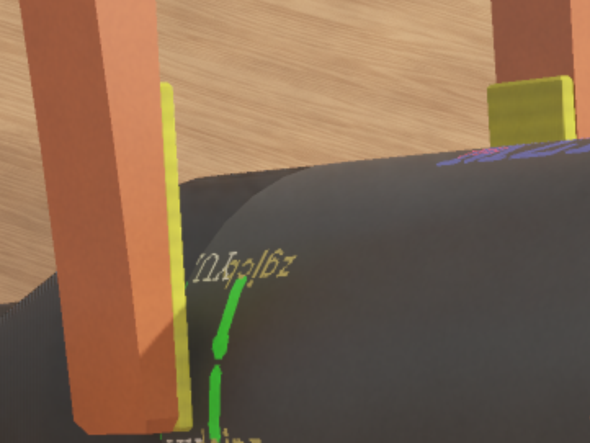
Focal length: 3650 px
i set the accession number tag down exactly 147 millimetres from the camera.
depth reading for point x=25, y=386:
443 millimetres
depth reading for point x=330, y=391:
394 millimetres
